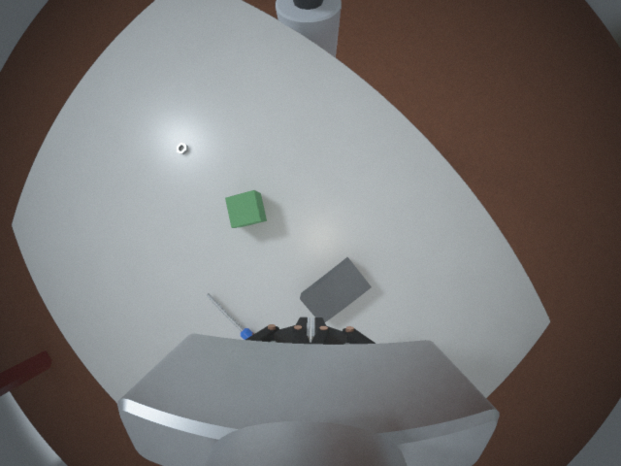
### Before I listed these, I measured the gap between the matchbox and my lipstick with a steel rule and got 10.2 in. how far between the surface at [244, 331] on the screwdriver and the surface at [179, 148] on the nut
9.2 in

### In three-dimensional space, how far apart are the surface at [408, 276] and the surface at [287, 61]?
11.8 in

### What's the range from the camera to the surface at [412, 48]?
35.3 in

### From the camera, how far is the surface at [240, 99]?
10.7 in

